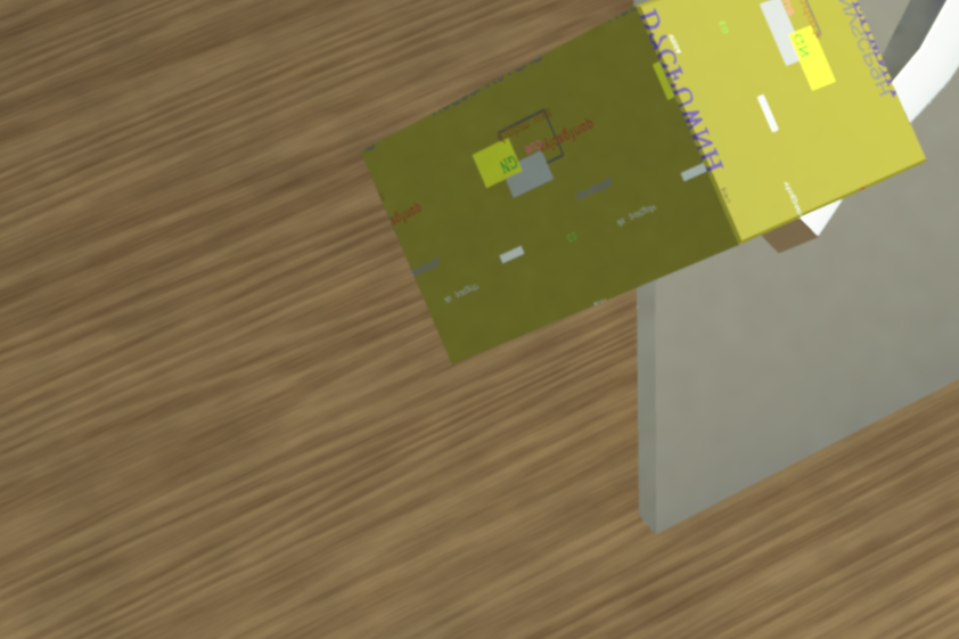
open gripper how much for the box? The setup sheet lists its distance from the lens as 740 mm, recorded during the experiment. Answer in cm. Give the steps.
Depth ~ 74.0 cm, as given
Endpoints: (589, 29), (690, 265)
Span in the image = sqrt((690 - 589)**2 + (265 - 29)**2) = 257 px
Focal length ~ 2900 px
Actual span = depth * span in the image / focal length = 74.0 * 257 / 2900 = 6.6 cm
